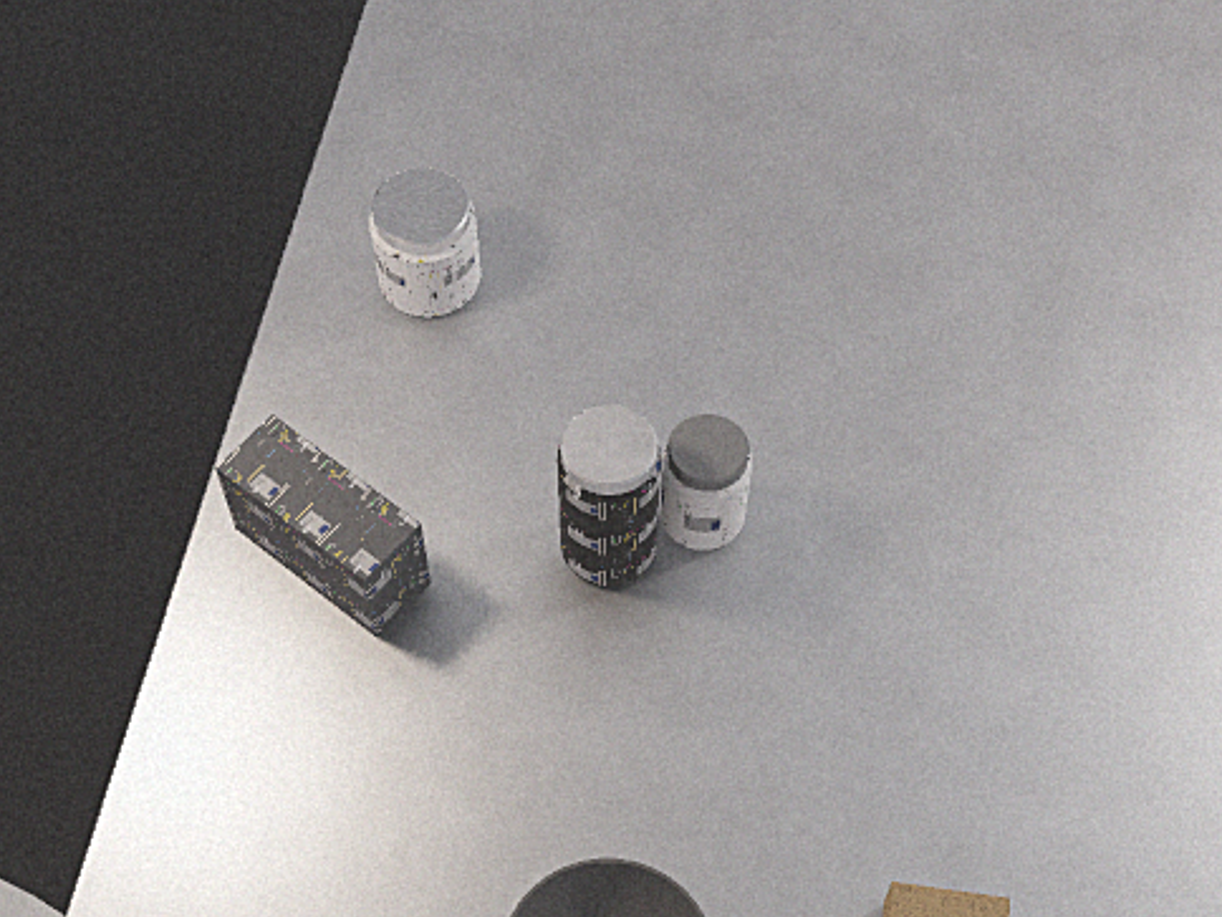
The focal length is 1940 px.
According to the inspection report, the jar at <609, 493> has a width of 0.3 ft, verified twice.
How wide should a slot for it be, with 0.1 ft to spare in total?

0.4 ft

